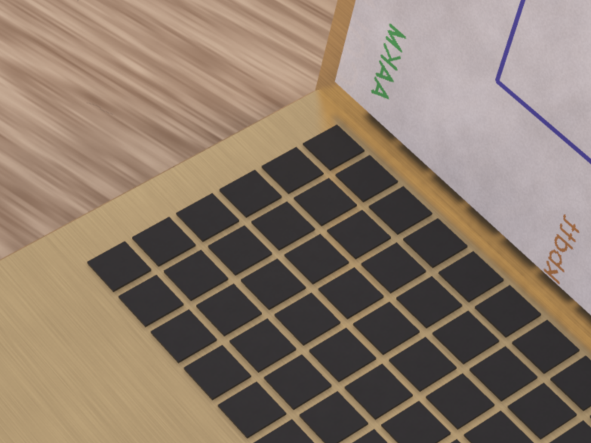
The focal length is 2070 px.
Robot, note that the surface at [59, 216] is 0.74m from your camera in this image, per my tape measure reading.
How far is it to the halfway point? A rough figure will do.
0.37m.

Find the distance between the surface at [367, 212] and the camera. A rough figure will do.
0.73m.

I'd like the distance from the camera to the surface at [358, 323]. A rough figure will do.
0.7m.

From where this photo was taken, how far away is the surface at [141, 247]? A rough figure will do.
0.71m.

